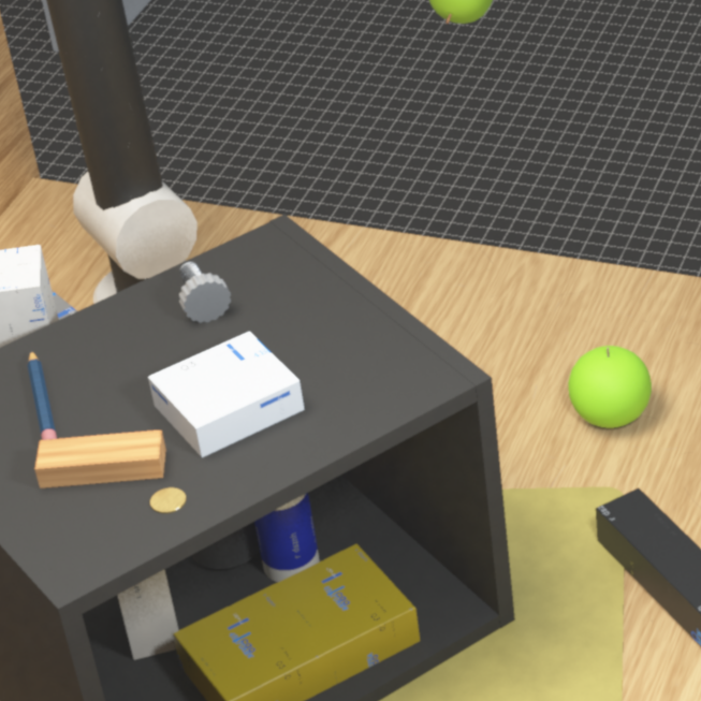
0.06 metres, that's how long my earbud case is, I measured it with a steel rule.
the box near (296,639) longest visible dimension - 0.18 metres
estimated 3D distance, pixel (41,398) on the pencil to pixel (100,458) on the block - 0.1 metres
